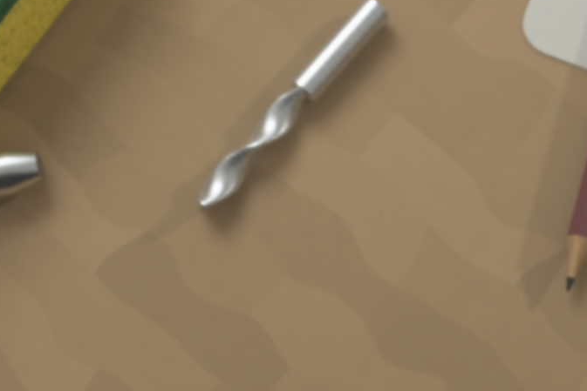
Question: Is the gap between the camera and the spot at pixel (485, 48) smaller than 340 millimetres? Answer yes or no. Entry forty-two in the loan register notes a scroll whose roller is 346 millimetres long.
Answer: yes

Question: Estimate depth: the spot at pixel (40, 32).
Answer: about 271 millimetres

